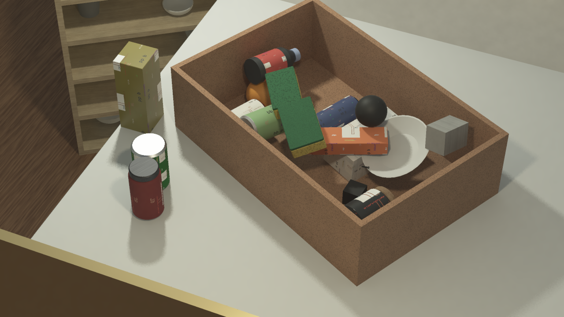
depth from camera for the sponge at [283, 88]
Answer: Roughly 2.5 meters
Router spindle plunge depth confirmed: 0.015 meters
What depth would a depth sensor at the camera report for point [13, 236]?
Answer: Roughly 1.9 meters
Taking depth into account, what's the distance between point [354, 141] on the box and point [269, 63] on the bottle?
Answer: Roughly 0.3 meters
